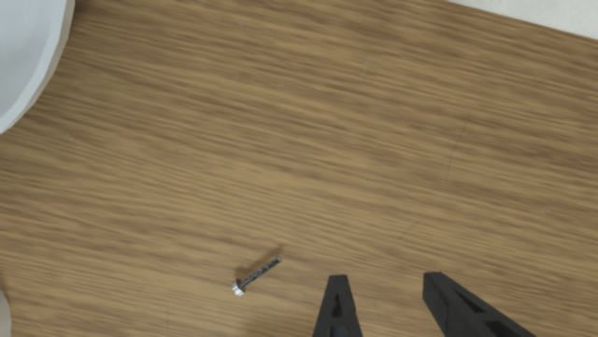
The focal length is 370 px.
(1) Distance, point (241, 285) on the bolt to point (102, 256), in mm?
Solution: Somewhere around 65 millimeters.
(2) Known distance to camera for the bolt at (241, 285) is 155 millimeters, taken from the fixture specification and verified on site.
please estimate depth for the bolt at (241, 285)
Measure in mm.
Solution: 155 millimeters.
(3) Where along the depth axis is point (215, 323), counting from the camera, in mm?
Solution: It's 164 millimeters away.
